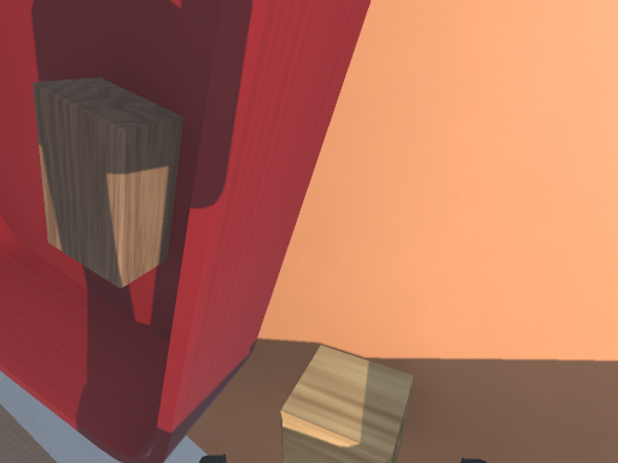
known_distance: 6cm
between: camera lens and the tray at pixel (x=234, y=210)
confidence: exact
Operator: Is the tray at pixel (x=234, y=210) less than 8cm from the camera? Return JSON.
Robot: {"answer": true}
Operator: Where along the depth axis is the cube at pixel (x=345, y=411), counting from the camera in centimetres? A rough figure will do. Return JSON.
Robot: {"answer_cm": 9}
